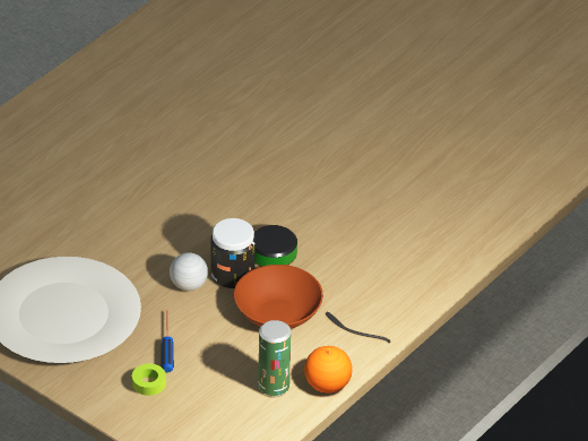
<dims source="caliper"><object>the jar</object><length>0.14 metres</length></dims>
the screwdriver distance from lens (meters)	5.52
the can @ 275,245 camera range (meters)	5.72
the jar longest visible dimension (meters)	0.14
